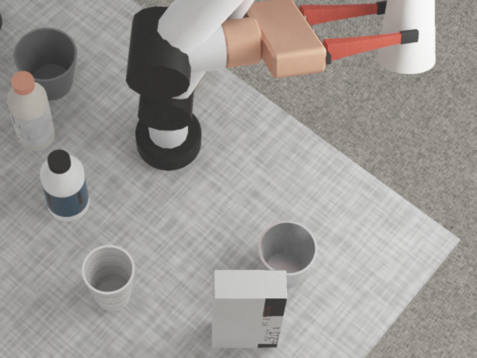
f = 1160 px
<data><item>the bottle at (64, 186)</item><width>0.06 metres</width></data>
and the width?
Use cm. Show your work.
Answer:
Actual span ≈ 6.0 cm, as given
So the width is 6.0 cm.
